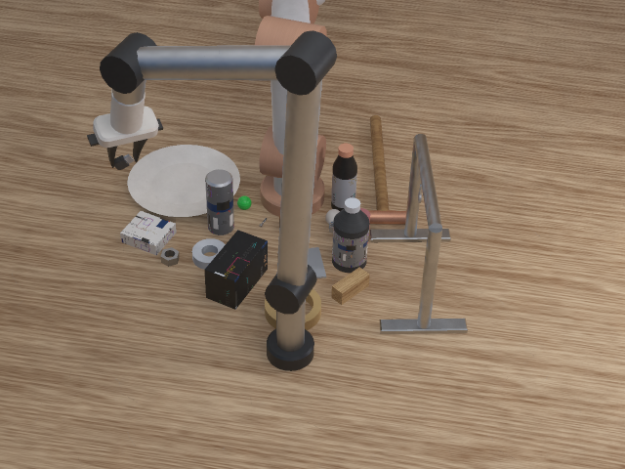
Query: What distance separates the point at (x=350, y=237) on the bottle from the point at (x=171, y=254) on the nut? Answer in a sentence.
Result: Measured in 3D, the distance from the point at (x=350, y=237) on the bottle to the point at (x=171, y=254) on the nut is 0.4 metres.
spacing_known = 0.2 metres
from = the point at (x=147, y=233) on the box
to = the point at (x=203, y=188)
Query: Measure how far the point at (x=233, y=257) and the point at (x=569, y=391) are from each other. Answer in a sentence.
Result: Measured point to point, the point at (x=233, y=257) and the point at (x=569, y=391) are 0.7 metres apart.
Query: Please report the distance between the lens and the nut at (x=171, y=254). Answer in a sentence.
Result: The nut at (x=171, y=254) has a depth from the camera of 2.4 metres.
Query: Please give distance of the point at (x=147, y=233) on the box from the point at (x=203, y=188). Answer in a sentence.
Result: Measured point to point, the point at (x=147, y=233) on the box and the point at (x=203, y=188) are 0.2 metres apart.
